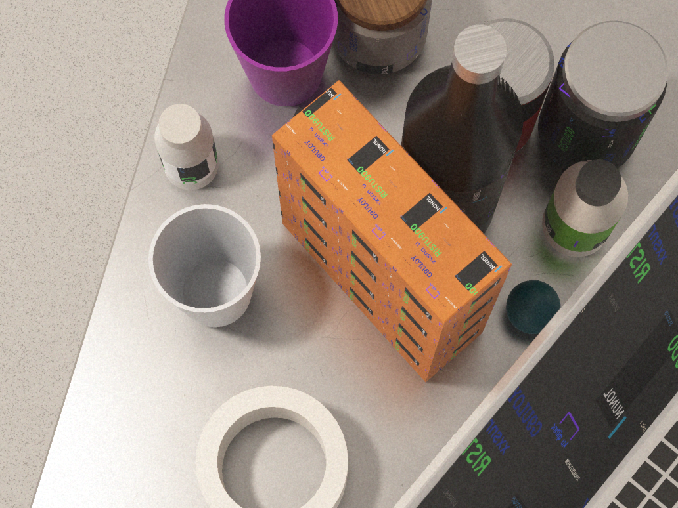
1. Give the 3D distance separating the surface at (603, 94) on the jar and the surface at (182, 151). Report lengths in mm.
299 millimeters
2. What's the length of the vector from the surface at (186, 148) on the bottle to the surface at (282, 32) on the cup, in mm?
148 millimeters
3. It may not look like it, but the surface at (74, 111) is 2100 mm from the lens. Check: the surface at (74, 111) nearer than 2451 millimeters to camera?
yes
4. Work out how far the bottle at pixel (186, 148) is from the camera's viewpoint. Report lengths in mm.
1135 millimeters
